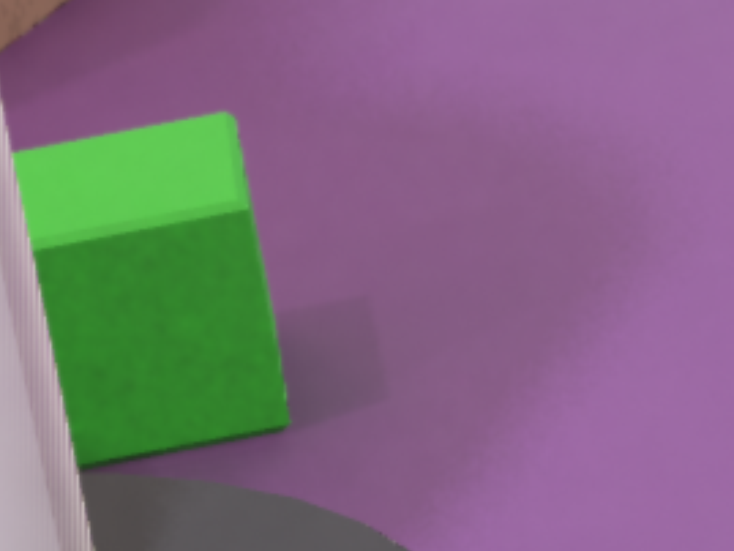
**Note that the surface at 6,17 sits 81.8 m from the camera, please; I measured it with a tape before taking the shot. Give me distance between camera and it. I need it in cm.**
About 81.8 centimeters, going by the photo. Is 81.8 m a typo?

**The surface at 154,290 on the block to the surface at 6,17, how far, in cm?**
Roughly 20.4 centimeters

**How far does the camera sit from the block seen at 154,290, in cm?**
Roughly 61.9 centimeters

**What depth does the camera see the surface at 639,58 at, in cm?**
Roughly 74.8 centimeters

